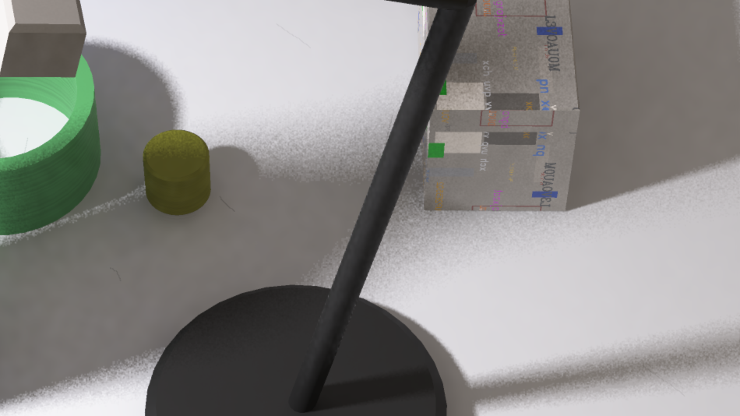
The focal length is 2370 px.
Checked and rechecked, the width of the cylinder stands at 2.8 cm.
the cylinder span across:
2.8 cm
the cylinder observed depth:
101.4 cm
